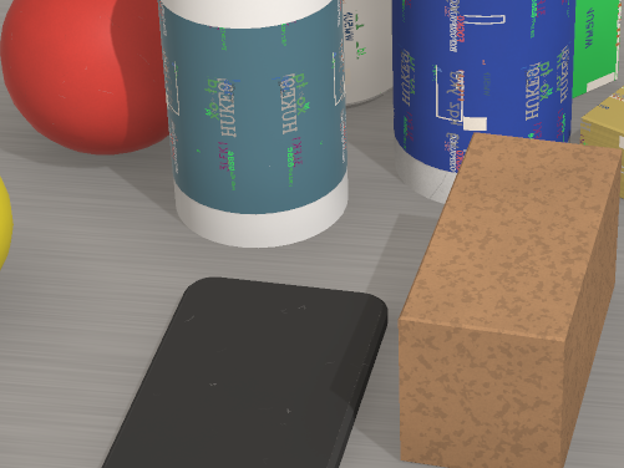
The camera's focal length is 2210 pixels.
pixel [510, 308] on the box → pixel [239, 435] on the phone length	10 centimetres
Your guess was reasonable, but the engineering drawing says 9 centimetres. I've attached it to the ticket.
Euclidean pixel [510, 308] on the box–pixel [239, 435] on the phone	9 centimetres
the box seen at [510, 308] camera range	61.3 centimetres
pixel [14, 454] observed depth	65 centimetres
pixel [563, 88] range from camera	73.7 centimetres
